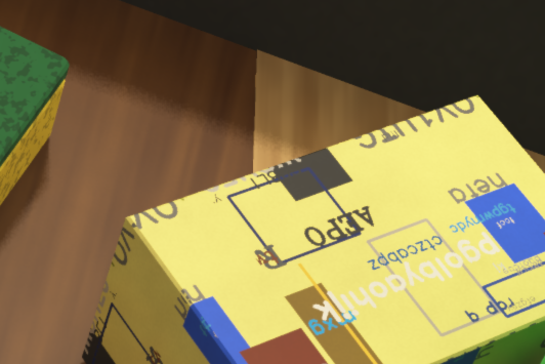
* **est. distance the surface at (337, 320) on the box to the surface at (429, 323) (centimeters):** 2.6
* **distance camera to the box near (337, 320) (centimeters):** 64.6
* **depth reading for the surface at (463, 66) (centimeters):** 78.3
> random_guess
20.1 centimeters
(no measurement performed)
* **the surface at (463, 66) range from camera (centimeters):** 78.3
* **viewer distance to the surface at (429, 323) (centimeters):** 65.3
